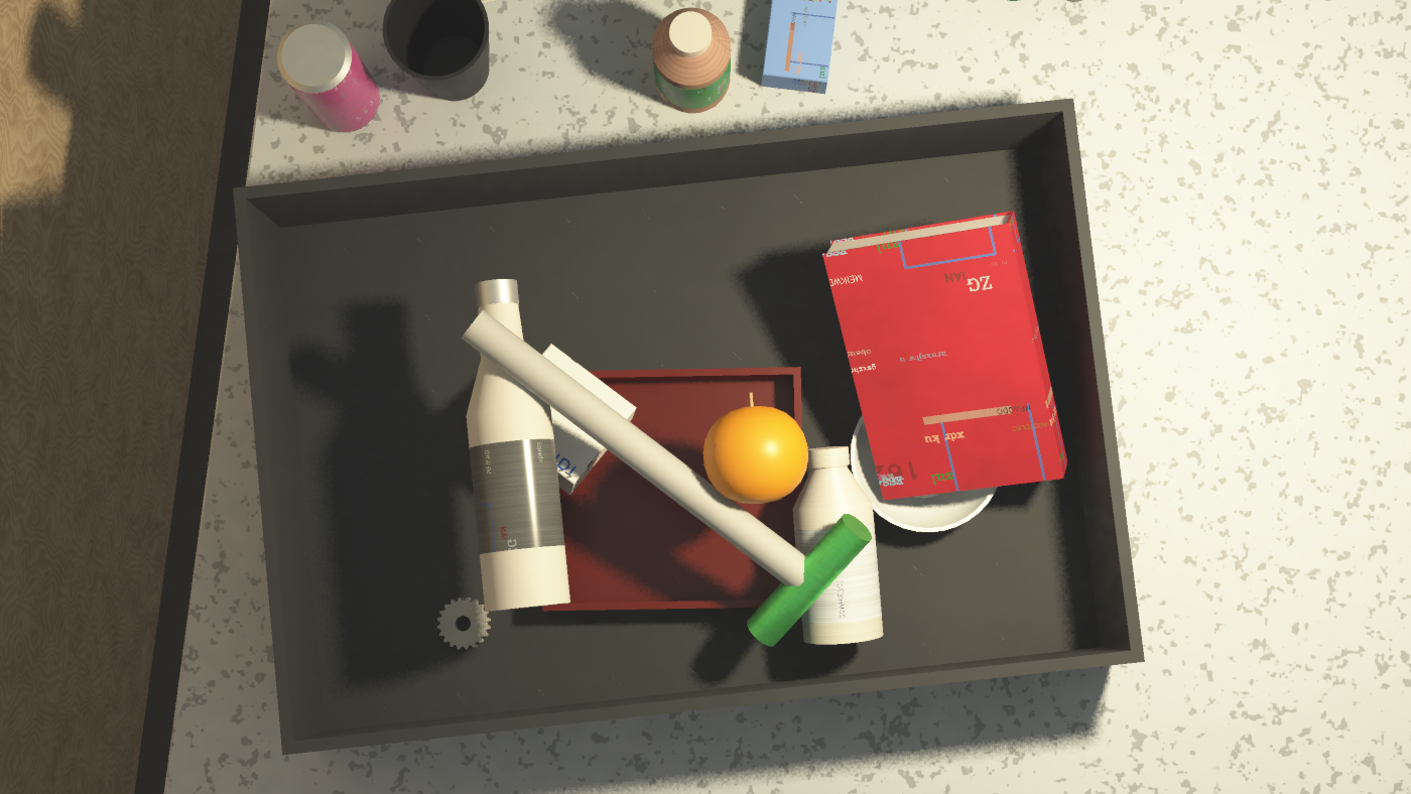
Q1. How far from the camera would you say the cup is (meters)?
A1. 1.64 m

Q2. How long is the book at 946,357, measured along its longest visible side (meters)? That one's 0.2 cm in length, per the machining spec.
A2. That 0.2 cm doesn't fit this picture. I'd estimate 0.2 m.

